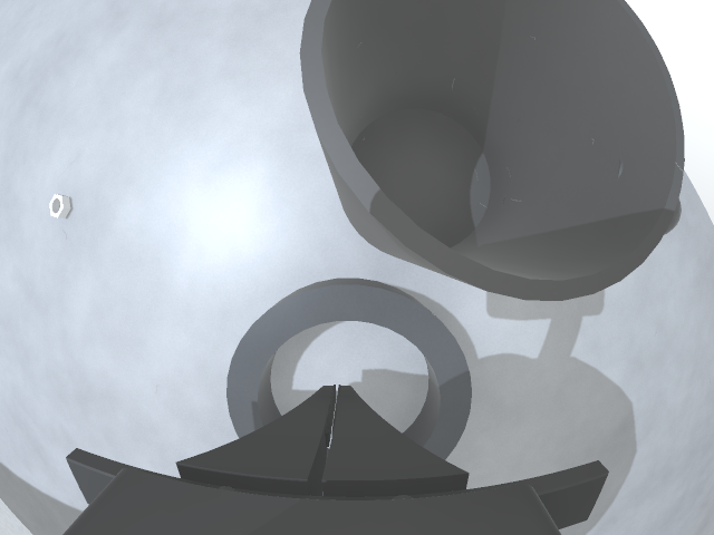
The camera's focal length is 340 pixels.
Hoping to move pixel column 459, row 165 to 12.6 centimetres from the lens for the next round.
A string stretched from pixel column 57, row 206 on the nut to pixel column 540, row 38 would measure 23.9 centimetres.
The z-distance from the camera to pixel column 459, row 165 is 14.4 centimetres.
